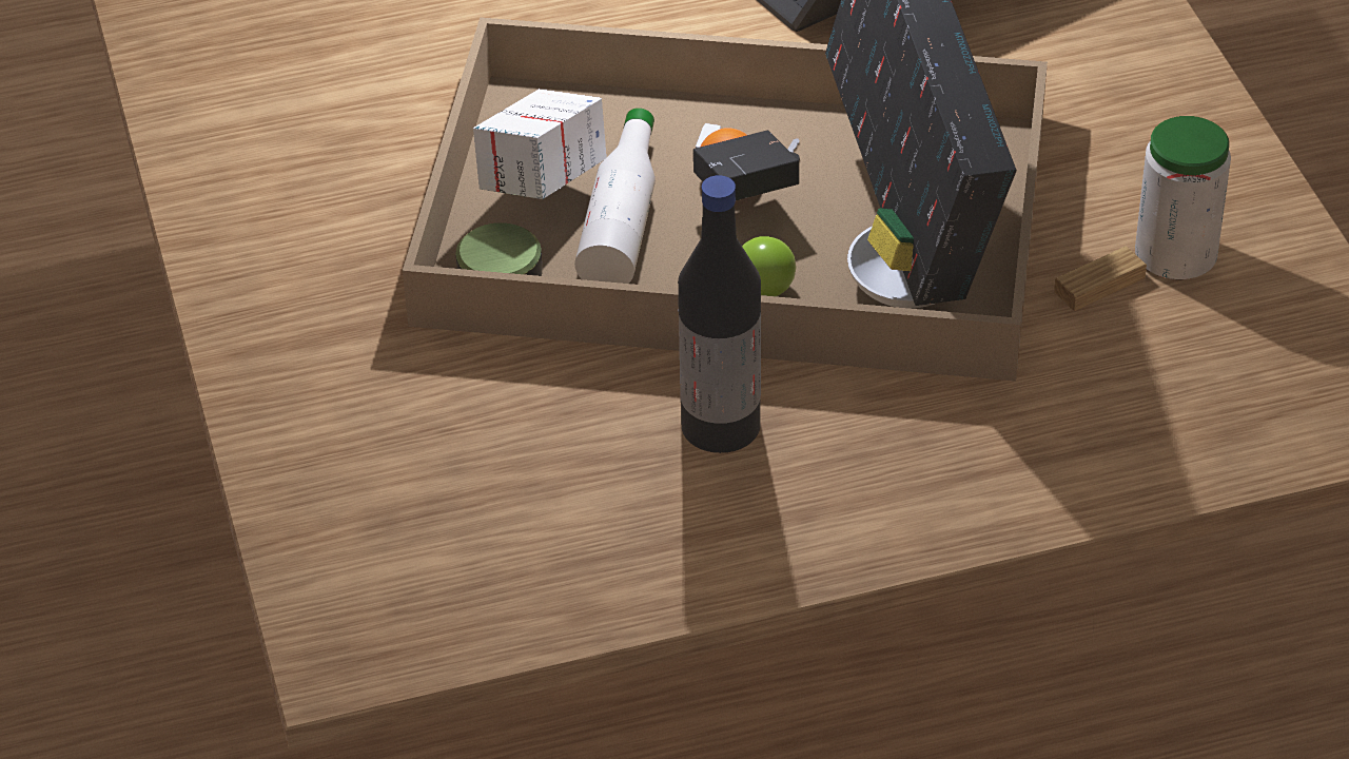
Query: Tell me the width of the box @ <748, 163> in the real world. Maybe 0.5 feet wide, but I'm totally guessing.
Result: approx. 0.3 feet
